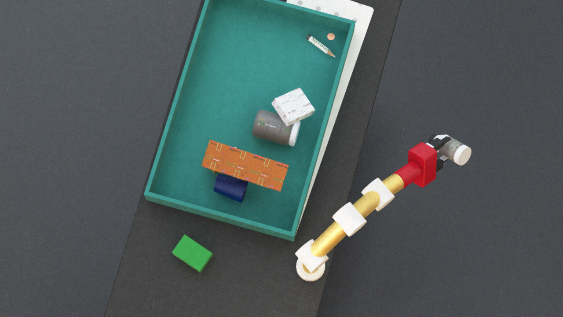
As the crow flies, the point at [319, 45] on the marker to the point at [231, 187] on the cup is 0.46 metres.
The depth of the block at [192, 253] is 3.3 metres.
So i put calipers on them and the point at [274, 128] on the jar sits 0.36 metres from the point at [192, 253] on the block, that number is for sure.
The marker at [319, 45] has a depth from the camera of 3.21 metres.
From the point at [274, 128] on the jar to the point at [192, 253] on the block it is 0.36 metres.
